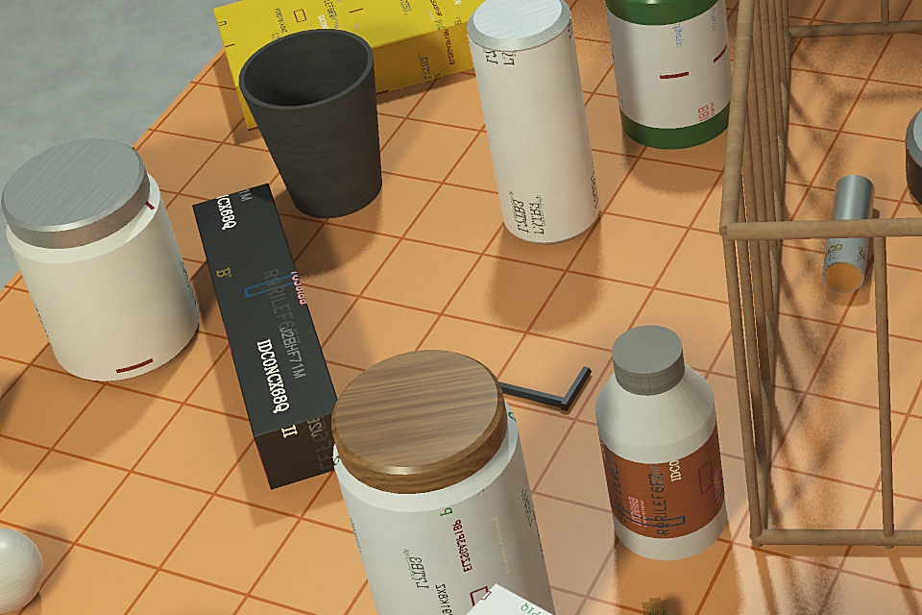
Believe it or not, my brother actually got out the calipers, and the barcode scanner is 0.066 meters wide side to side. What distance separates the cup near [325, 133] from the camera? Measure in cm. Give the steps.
Physical size ≈ 6.5 cm
Endpoints: (268, 147), (375, 97)
Size in the image = sqrt((375 - 268)^2 + (147 - 97)^2) = 118 px
Focal length ≈ 1980 px
Depth = focal length * physical size / size in the image = 1980 * 6.5 / 118 = 109.1 cm
